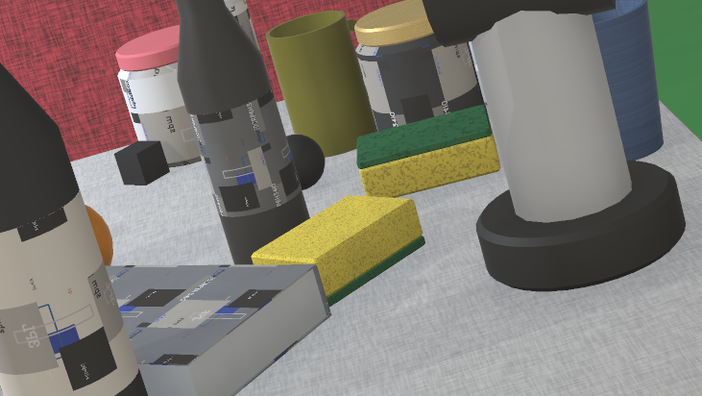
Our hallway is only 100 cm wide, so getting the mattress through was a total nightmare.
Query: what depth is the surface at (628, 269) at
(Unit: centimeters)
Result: Approx. 107.9 cm.
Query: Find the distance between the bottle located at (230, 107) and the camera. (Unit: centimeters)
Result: Approx. 122.5 cm.
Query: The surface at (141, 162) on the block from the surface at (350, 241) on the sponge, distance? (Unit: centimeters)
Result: Approx. 39.7 cm.
